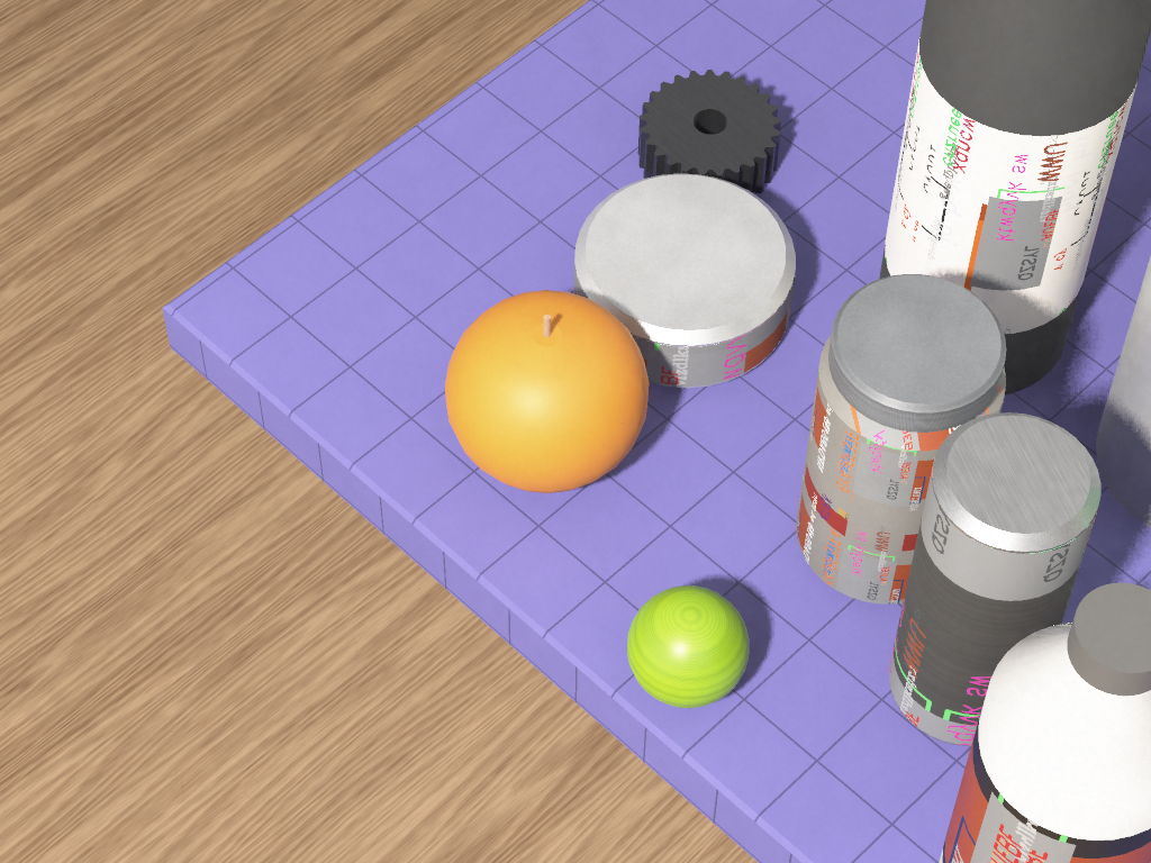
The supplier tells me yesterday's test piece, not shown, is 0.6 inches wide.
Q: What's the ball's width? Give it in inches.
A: ~1.7 inches
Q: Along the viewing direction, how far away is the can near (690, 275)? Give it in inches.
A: ~38.6 inches
